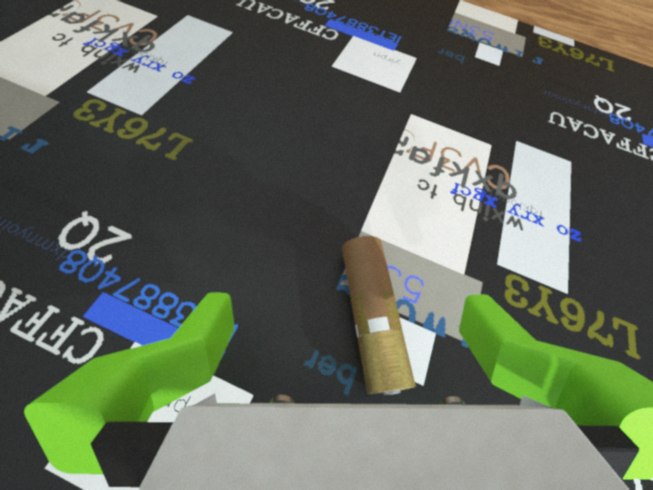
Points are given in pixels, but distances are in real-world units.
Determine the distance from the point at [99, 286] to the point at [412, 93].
9.6 in
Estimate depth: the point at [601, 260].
7.3 in
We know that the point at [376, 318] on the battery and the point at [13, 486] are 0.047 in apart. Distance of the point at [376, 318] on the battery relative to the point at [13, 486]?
It looks closer to 5.9 in, so I'd double-check that 0.047 in.
